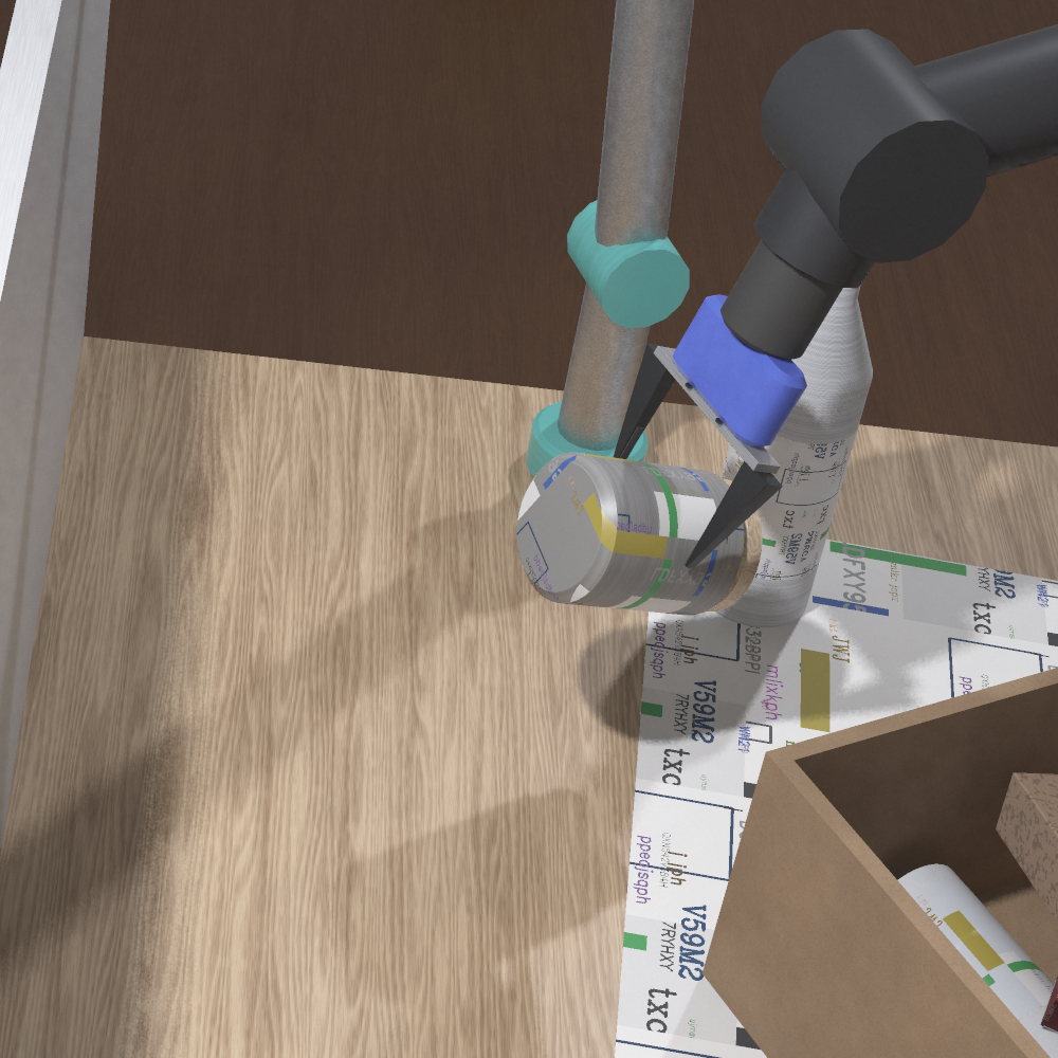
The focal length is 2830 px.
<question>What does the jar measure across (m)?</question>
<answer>0.08m.</answer>
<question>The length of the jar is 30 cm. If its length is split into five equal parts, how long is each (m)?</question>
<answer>0.06m.</answer>
